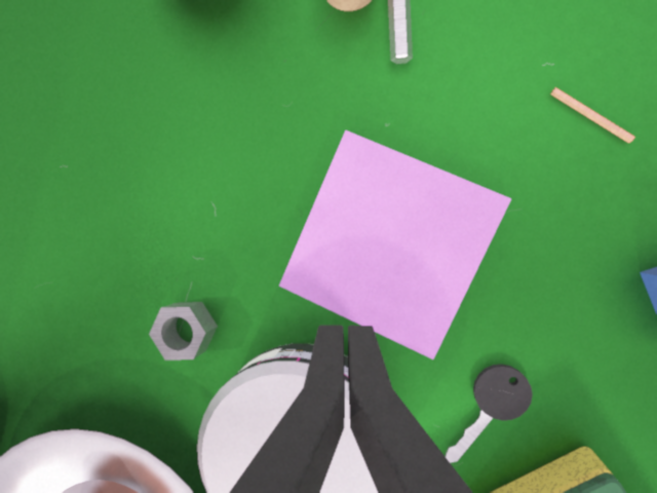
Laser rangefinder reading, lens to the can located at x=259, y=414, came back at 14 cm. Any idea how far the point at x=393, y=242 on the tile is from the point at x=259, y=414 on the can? around 7.6 cm
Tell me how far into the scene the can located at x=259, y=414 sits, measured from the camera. 14 cm
